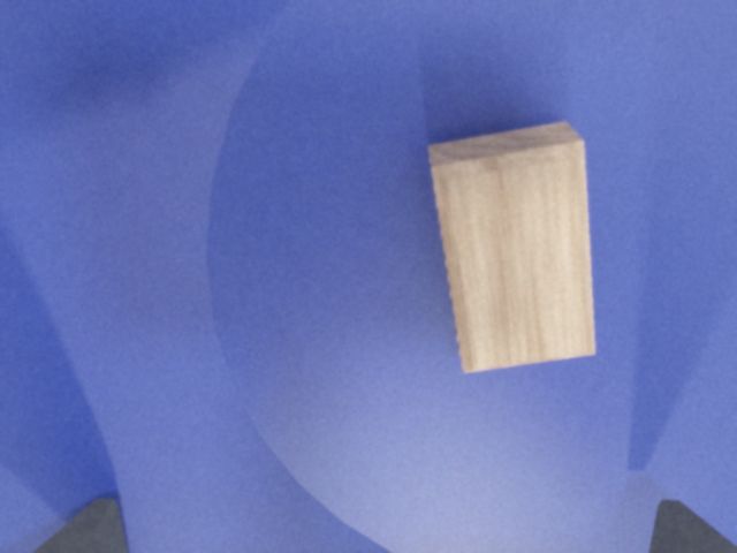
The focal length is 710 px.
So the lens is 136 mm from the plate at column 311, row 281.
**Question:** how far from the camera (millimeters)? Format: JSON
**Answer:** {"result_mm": 136}

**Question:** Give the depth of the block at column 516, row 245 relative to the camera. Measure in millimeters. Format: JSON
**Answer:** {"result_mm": 115}

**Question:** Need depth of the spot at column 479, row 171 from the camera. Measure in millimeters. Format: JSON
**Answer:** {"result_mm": 110}

